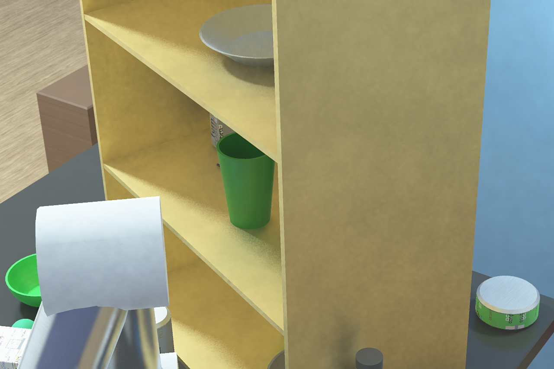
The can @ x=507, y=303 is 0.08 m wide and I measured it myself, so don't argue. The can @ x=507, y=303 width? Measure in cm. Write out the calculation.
Physical size = 8.0 cm (your figure)
No estimate is needed, so the answer is 8.0 cm.
